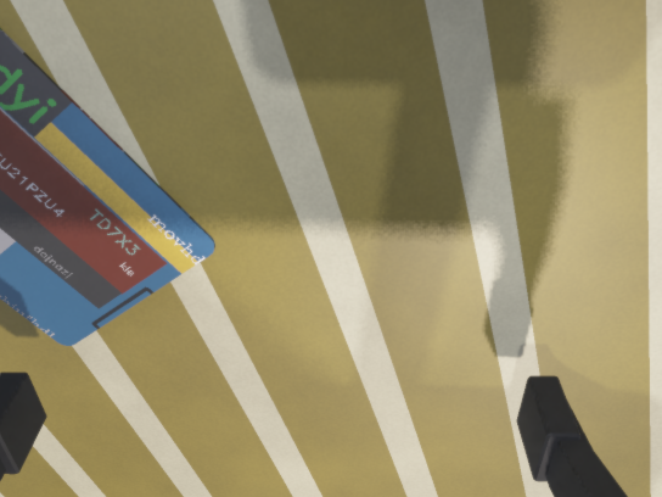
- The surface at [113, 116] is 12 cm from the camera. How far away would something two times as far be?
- 24 cm.
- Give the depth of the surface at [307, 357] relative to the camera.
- 15.6 cm.
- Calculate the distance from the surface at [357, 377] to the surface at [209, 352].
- 3.9 cm.
